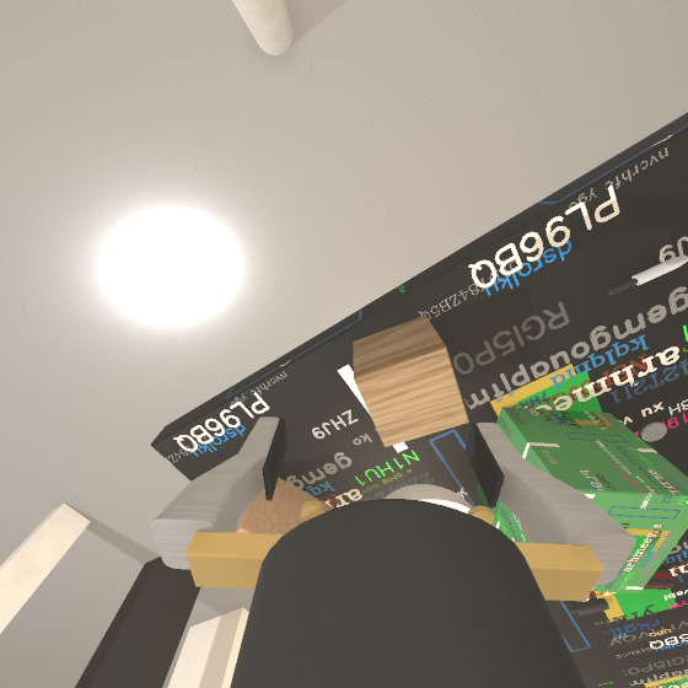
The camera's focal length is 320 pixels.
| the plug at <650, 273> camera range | 21 cm. |
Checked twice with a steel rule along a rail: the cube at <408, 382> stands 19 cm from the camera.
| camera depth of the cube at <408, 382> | 19 cm. |
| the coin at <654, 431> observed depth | 26.8 cm. |
